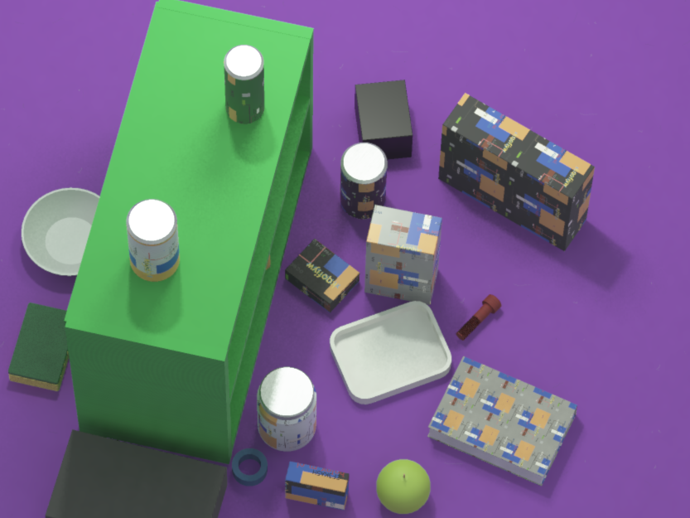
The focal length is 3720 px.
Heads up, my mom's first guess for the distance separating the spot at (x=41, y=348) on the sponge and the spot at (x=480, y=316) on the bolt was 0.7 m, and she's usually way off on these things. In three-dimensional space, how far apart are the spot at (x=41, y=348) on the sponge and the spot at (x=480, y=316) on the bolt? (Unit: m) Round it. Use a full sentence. The vector from the spot at (x=41, y=348) on the sponge to the spot at (x=480, y=316) on the bolt has a length of 0.6 m.
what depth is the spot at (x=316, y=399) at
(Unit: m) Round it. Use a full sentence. The range from the camera to the spot at (x=316, y=399) is 5.1 m.
